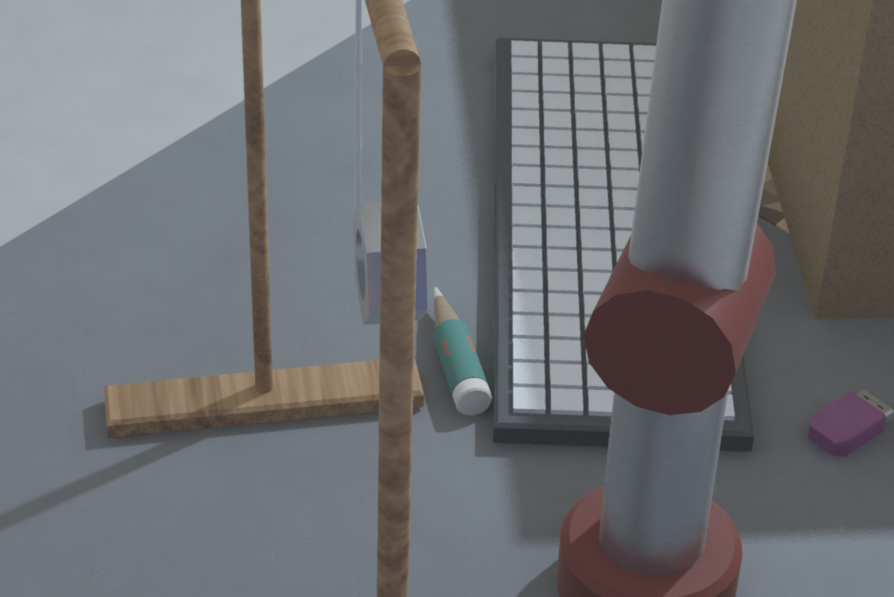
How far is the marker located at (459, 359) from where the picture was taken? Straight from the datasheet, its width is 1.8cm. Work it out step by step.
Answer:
Physical span = 1.8 cm (given)
Edge pixels: (439, 356), (473, 345)
Span in the image = sqrt((473 - 439)^2 + (356 - 345)^2) = 36 px
Focal length ≈ 2150 px
Depth = focal length * physical span / span in the image = 2150 * 1.8 / 36 = 107.5 cm
